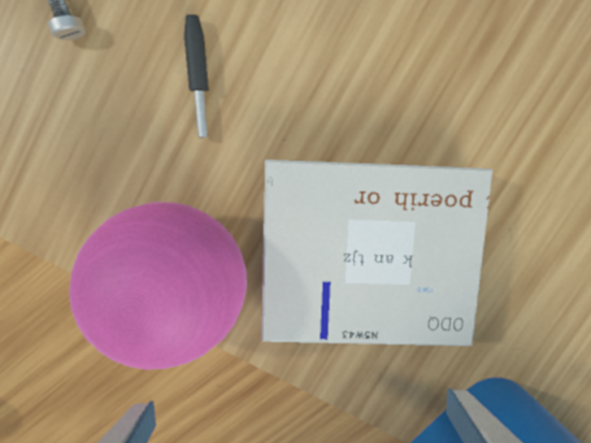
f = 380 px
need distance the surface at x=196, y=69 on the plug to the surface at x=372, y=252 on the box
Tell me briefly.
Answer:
They're about 9.4 cm apart.
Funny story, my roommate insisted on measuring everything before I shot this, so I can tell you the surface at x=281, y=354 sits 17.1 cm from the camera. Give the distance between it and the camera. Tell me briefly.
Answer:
The answer is 17.1 cm.
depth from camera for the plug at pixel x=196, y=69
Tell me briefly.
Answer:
14.5 cm from the camera.
